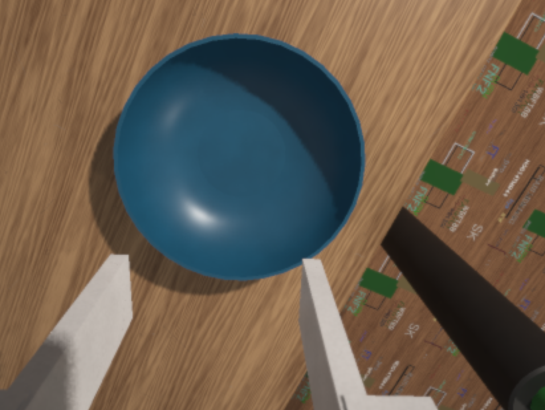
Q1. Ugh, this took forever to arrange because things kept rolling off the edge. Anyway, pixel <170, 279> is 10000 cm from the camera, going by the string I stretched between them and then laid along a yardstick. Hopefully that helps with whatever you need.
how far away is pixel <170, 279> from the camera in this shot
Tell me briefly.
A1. About 38.8 cm, going by the photo. Is 10000 cm a typo?

